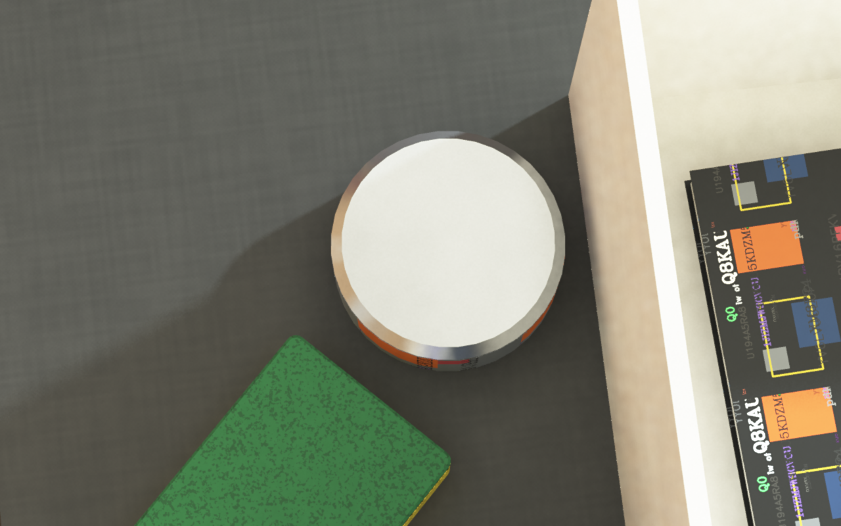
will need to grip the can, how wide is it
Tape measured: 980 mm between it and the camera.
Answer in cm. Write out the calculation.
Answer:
Depth ~ 98.0 cm (as stated)
Edges: (331, 250), (564, 250)
Apparent size = 564 - 331 = 233 px
Focal length ~ 2050 px
Actual size = depth * apparent size / focal length = 98.0 * 233 / 2050 = 11.1 cm
